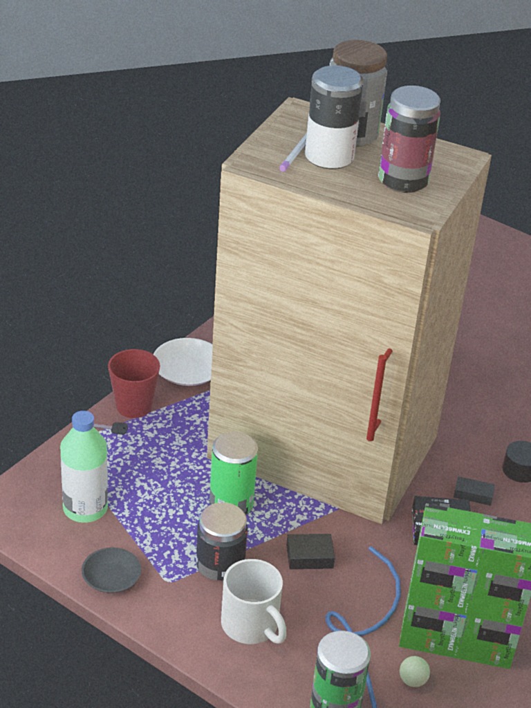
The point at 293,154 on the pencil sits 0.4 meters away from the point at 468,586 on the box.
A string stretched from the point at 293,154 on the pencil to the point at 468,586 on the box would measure 0.4 meters.
